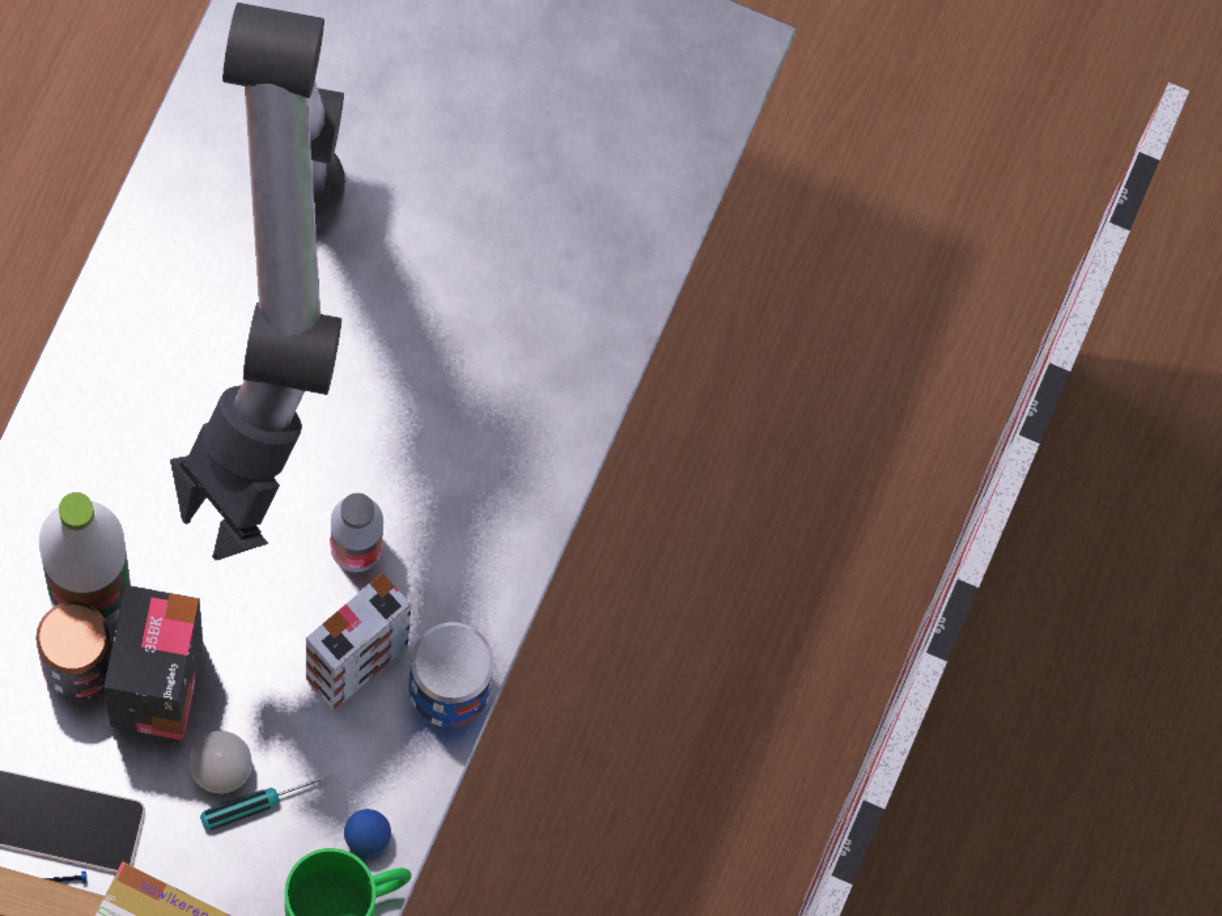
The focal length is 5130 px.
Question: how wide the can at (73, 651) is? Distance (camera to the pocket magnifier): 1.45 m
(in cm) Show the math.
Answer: Depth ≈ 455.2 cm
Opposite edges: (40, 658), (110, 644)
Size in the image = √((110 − 40)² + (658 − 644)²) = 71 px
Actual size = depth × size in the image / focal length = 455.2 × 71 / 5130 = 6.3 cm
